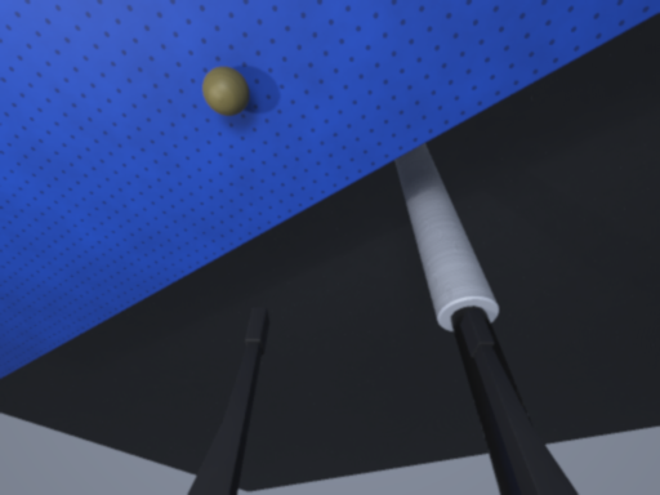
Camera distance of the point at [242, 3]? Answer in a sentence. Along the camera's viewing axis, the point at [242, 3] is 266 millimetres out.
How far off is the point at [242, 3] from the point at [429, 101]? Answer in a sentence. Taking depth into account, the point at [429, 101] and the point at [242, 3] are 181 millimetres apart.
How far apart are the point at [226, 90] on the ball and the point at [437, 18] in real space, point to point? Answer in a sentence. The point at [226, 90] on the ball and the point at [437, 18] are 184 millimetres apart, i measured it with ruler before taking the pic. The Euclidean distance from the point at [226, 90] on the ball to the point at [437, 18] measures 184 millimetres.
